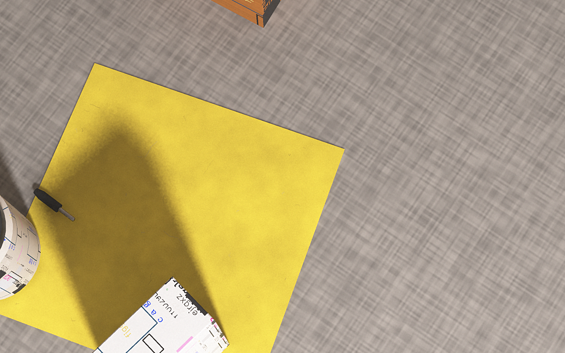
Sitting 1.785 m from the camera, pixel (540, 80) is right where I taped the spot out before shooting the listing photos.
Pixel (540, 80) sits 1.785 m from the camera.
